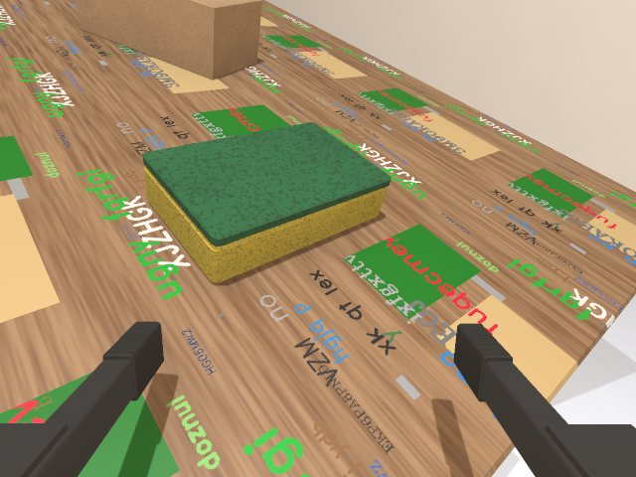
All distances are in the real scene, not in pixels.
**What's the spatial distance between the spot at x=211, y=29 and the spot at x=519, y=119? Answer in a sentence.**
The Euclidean distance from the spot at x=211, y=29 to the spot at x=519, y=119 measures 47.2 cm.

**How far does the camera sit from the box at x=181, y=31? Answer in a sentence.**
The range from the camera to the box at x=181, y=31 is 34.9 cm.

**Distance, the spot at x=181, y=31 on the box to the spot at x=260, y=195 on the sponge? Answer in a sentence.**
As the crow flies, the spot at x=181, y=31 on the box to the spot at x=260, y=195 on the sponge is 24.4 cm.

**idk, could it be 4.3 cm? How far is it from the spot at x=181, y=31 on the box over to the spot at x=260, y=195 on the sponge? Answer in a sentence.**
Taking depth into account, the spot at x=181, y=31 on the box and the spot at x=260, y=195 on the sponge are 24.4 cm apart.

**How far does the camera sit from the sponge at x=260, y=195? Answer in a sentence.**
The camera sees the sponge at x=260, y=195 at a depth of 19.1 cm.

